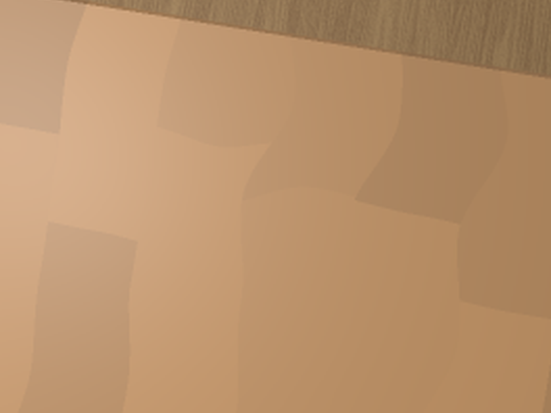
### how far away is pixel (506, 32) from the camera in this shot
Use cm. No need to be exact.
93 centimeters

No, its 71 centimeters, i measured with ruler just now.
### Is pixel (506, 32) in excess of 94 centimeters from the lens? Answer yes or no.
no

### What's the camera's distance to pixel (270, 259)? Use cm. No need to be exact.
16 centimeters

